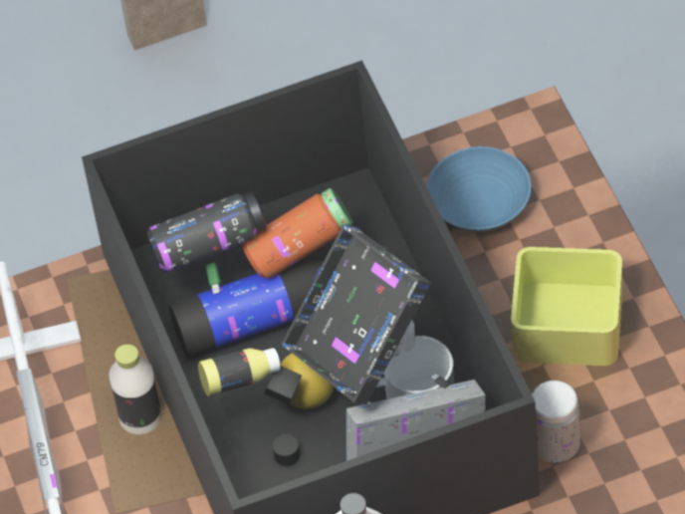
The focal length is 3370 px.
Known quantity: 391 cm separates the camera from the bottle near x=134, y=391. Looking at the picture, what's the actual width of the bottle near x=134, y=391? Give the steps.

Distance = 391.0 cm, as given
Opposite edges: (114, 393), (154, 384)
Size in pixels = √((154 − 114)² + (393 − 384)²) = 41 px
True size = distance × size in pixels / focal length = 391.0 × 41 / 3370 = 4.8 cm
